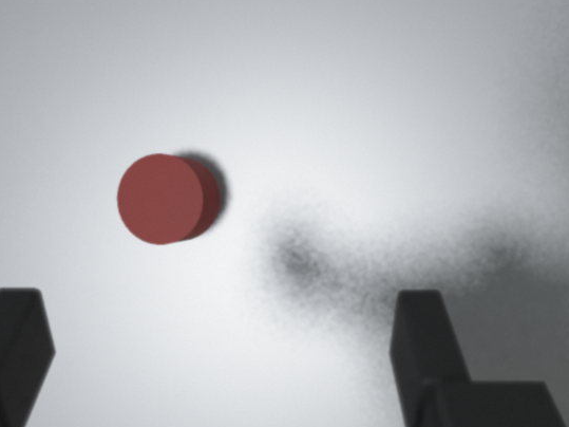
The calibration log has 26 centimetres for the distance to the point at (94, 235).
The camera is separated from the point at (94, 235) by 26 centimetres.
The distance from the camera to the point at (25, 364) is 11.9 centimetres.
